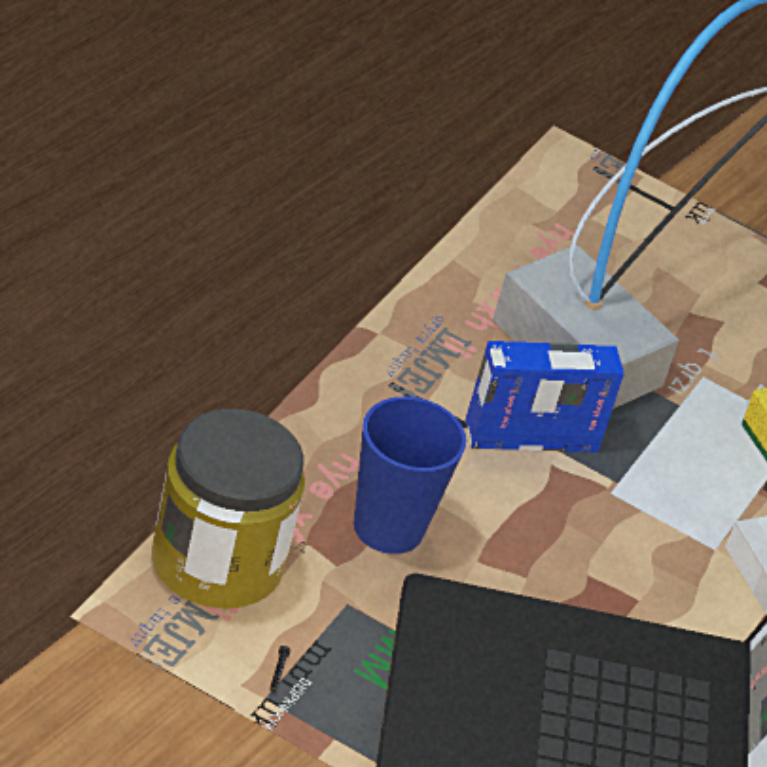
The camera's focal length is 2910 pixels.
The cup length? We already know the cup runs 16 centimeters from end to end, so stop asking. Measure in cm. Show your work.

Physical size: about 16.0 cm (as stated)
Answer: 16.0 cm
